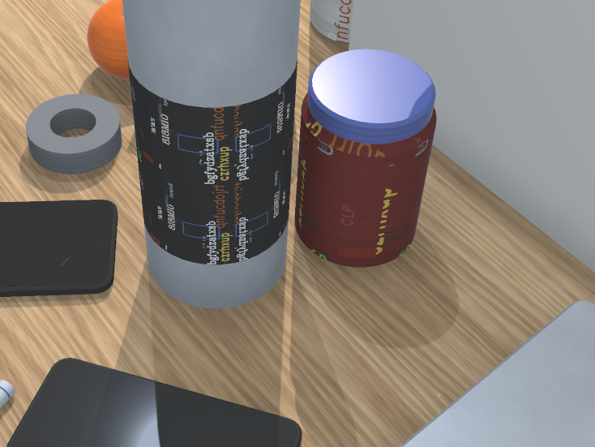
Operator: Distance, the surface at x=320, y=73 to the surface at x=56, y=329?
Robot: 21.5 cm
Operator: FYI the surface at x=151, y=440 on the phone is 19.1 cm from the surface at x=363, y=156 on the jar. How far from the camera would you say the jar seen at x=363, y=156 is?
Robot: 53 cm
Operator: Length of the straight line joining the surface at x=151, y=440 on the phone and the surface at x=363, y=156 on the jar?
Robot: 19.1 cm
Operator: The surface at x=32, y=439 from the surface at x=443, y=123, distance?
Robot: 34.8 cm
